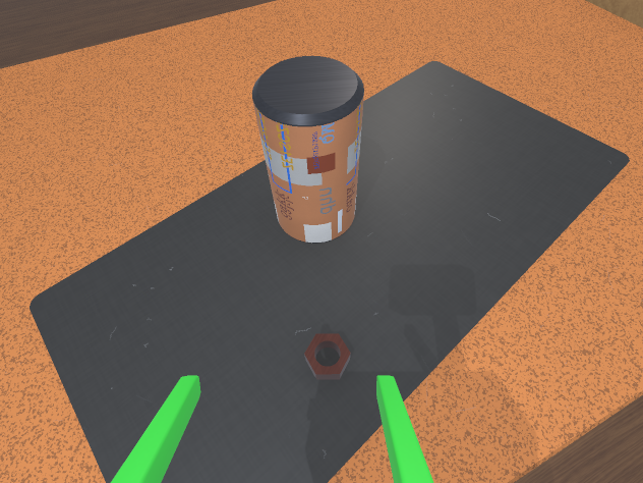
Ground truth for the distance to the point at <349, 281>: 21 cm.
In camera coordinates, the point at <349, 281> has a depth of 21 cm.
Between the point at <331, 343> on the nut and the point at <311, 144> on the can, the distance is 9.8 cm.
